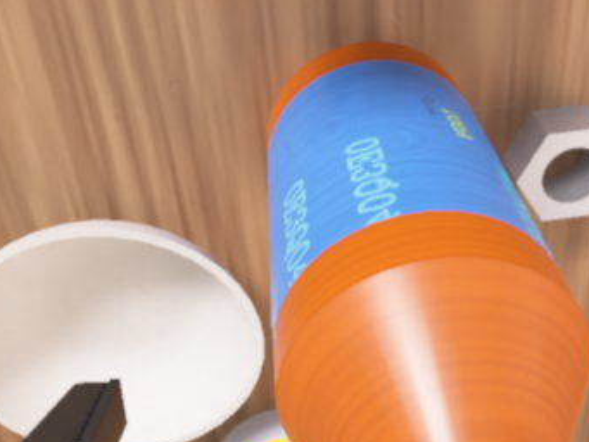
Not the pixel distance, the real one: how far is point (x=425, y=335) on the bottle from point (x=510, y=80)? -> approx 13 centimetres
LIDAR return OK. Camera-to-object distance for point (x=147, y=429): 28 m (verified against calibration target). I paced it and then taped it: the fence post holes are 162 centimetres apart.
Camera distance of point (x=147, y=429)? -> 28 m can't be right. It looks like about 27.8 centimetres.
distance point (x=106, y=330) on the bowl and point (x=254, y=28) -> Around 12.2 centimetres, point to point.
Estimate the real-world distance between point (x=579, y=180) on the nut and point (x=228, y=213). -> approx 11.8 centimetres
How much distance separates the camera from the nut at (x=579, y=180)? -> It's roughly 24.5 centimetres from the lens.
